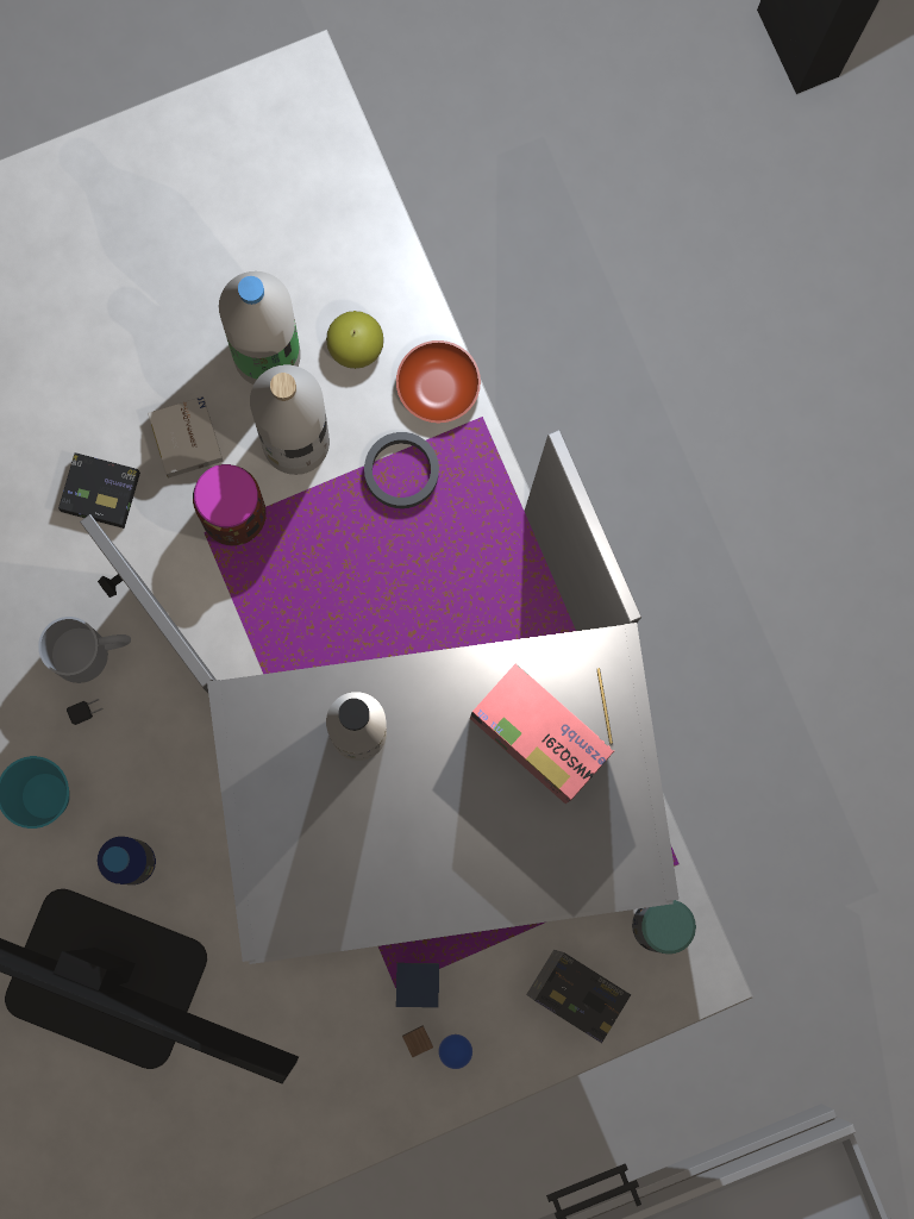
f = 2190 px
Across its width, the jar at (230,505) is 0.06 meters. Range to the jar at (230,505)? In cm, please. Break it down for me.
Physical size ≈ 6.0 cm (given)
Edges: (199, 519), (260, 489)
Size in the image = sqrt((260 - 199)^2 + (519 - 489)^2) = 68 px
Depth = focal length * physical size / size in the image = 2190 * 6.0 / 68 = 193.2 cm
